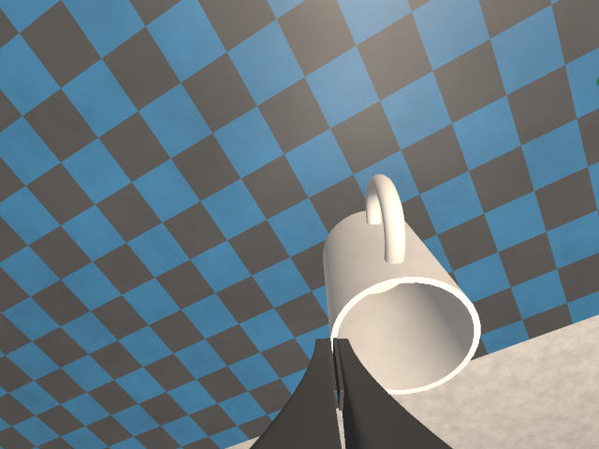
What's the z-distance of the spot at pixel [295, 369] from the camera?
Estimated at 11.1 inches.
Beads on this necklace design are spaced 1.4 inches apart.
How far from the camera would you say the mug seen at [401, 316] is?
About 8.4 inches.
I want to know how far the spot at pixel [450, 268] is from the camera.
I'd estimate 9.5 inches.
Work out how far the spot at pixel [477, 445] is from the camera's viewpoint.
It's roughly 59.8 inches from the lens.
